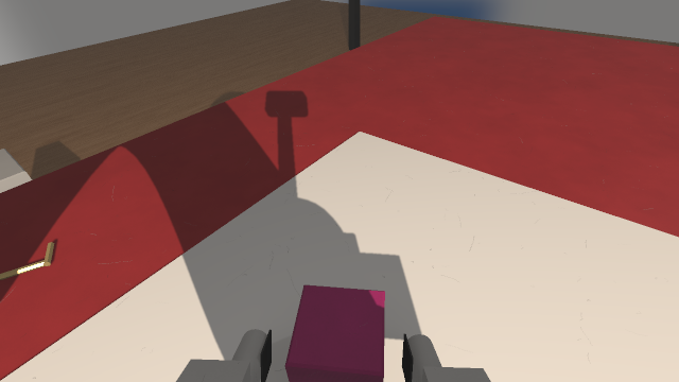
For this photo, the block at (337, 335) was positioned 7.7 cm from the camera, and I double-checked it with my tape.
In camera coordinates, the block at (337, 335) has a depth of 7.7 cm.
